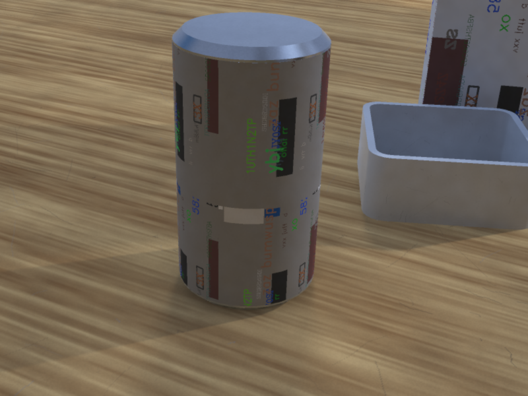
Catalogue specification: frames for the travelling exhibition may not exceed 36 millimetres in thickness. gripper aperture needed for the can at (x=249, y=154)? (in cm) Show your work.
Distance ≈ 30.0 cm
Opposite edges: (175, 161), (321, 161)
Size in the image = 321 − 175 = 146 px
Focal length ≈ 690 px
True size = distance × size in the image / focal length = 30.0 × 146 / 690 = 6.3 cm
